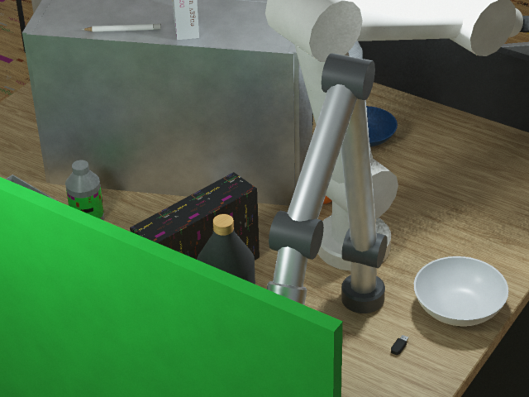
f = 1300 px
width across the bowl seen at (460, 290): 15 centimeters.
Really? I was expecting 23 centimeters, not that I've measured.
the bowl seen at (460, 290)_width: 15 centimeters.
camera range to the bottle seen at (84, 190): 235 centimeters.
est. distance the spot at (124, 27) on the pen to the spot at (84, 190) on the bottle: 30 centimeters.
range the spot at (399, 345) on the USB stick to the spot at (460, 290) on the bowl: 18 centimeters.
